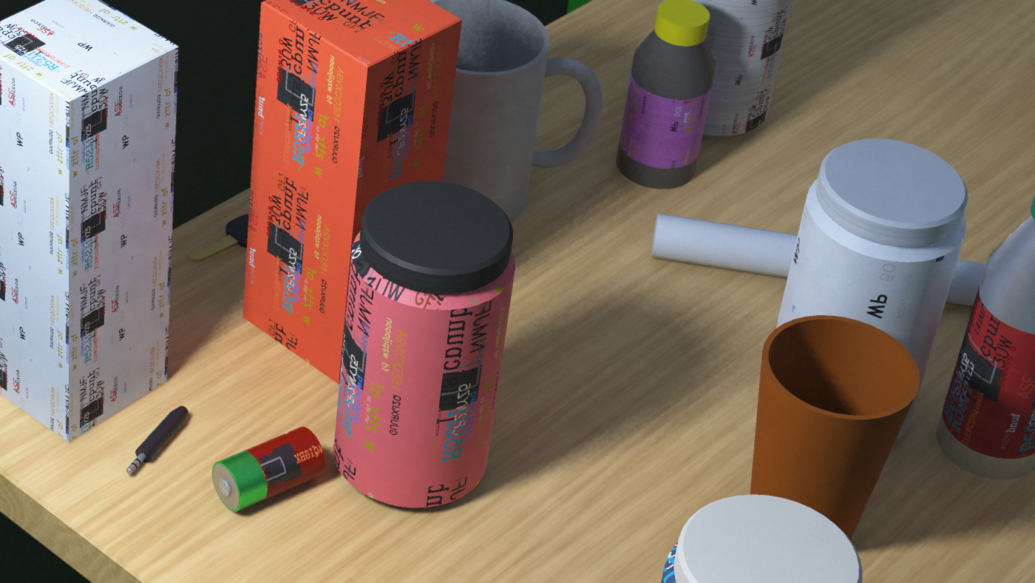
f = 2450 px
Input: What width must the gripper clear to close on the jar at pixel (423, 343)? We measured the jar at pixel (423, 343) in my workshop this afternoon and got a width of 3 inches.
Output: 3 inches
